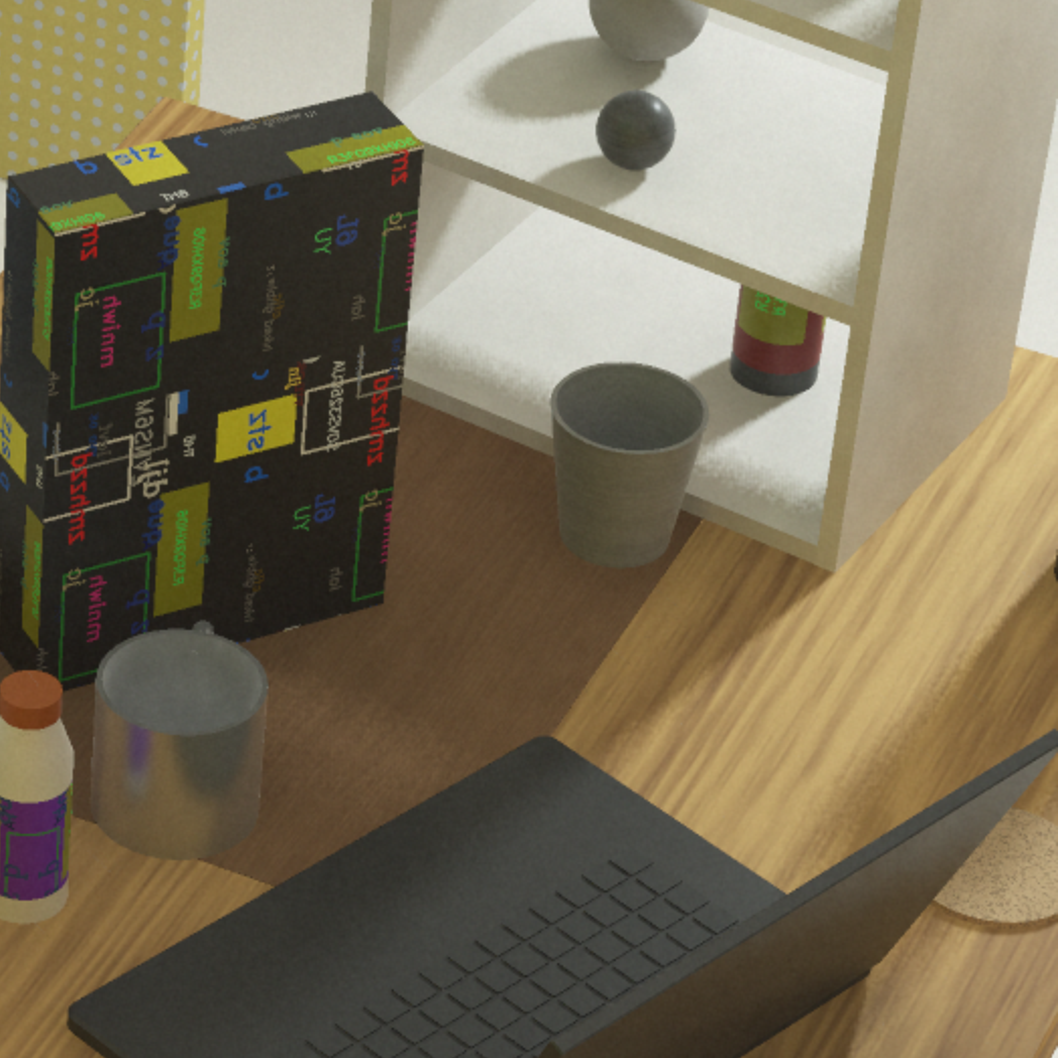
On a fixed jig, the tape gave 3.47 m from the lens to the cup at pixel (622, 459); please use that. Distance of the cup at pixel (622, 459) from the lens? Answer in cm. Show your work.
Depth = 347.0 cm (your figure)
There's nothing to calculate: the depth is 347.0 cm.
